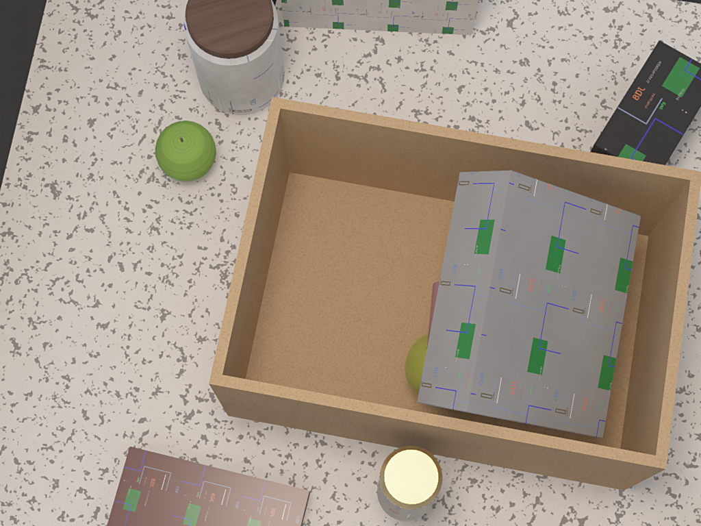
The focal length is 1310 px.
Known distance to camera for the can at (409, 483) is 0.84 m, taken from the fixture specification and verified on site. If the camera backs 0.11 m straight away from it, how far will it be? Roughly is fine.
0.95 m
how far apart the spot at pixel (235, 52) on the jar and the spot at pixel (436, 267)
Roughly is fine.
0.22 m
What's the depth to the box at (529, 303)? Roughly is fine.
0.83 m
